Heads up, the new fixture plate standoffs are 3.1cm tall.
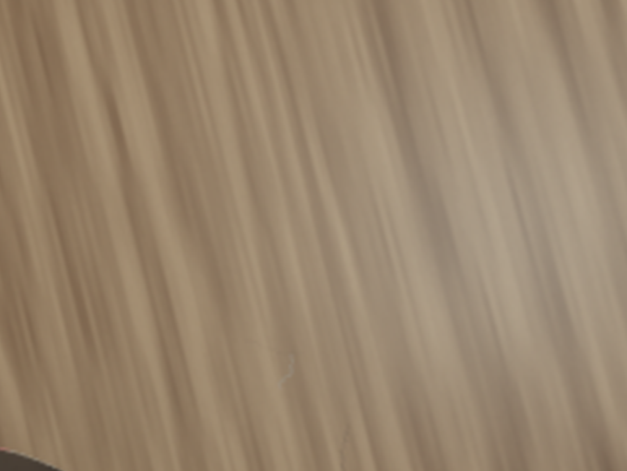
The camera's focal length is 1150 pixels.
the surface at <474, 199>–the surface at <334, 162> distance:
2.3cm.
